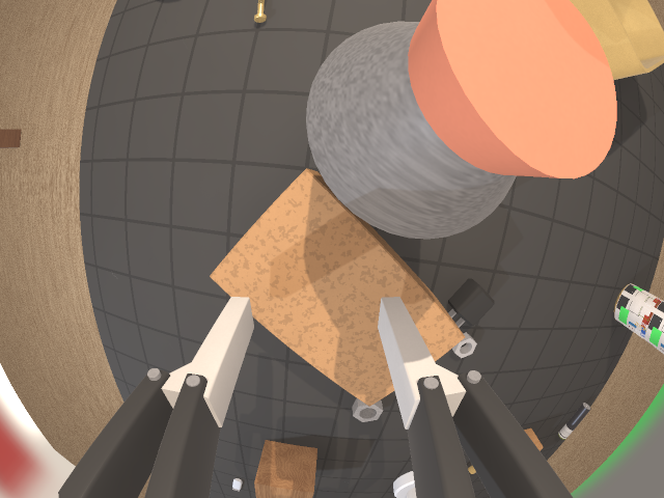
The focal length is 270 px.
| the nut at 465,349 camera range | 8 inches |
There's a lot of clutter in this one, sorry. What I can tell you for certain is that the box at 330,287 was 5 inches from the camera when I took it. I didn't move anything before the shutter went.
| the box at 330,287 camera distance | 5 inches |
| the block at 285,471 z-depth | 8 inches |
